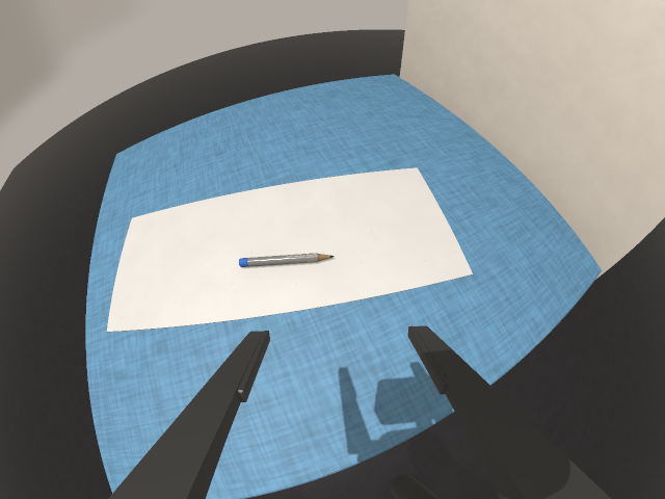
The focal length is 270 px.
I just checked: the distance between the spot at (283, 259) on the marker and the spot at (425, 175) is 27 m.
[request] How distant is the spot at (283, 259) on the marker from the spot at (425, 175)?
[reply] Roughly 27 cm. The 27 m figure must have the wrong number or unit.
